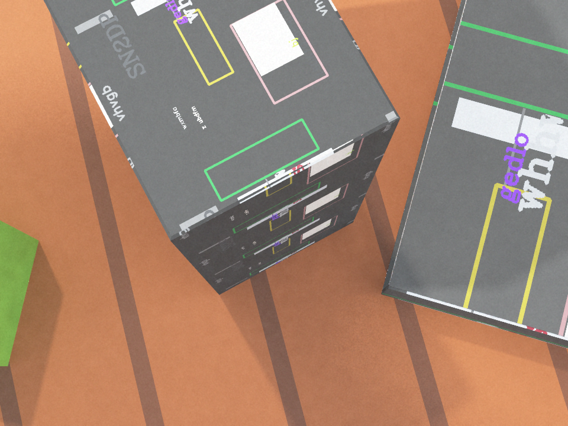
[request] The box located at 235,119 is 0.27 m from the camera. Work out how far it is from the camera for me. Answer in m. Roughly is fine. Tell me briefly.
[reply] The box located at 235,119 is at a depth of 0.27 m.
